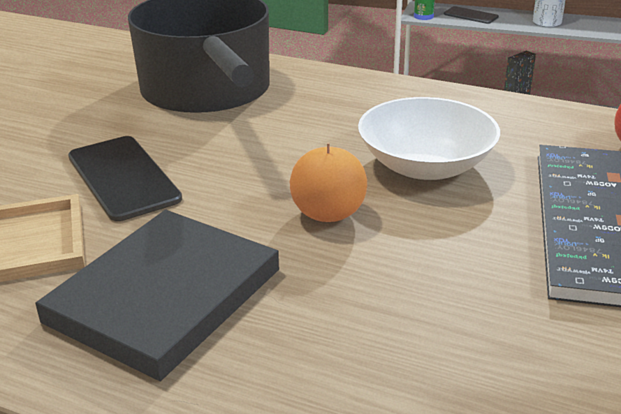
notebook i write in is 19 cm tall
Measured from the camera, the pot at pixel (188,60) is 91.1 cm away.
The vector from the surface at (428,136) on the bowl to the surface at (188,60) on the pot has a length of 28.6 cm.
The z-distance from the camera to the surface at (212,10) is 104.9 cm.
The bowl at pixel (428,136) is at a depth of 87.2 cm.
